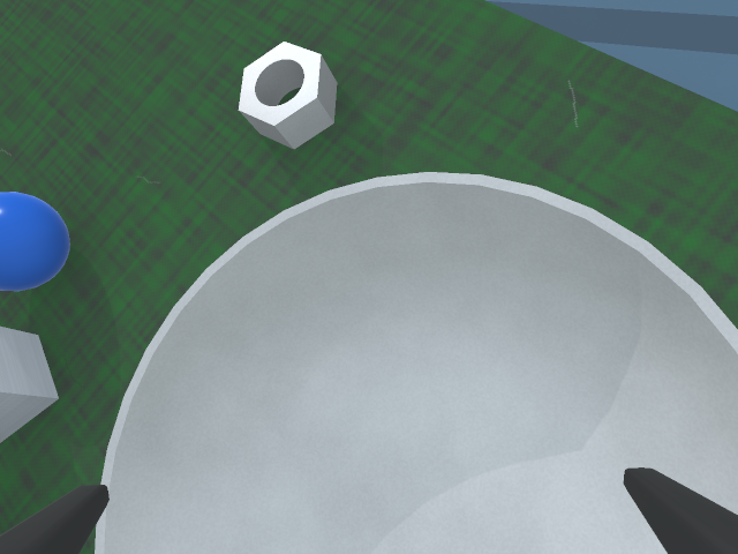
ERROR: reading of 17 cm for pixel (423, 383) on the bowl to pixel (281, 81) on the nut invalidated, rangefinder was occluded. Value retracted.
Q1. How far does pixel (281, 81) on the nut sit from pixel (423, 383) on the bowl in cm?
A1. roughly 13.1 centimetres

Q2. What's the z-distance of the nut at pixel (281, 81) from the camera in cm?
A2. roughly 21.4 centimetres

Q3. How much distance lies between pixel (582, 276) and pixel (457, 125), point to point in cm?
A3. roughly 8 centimetres

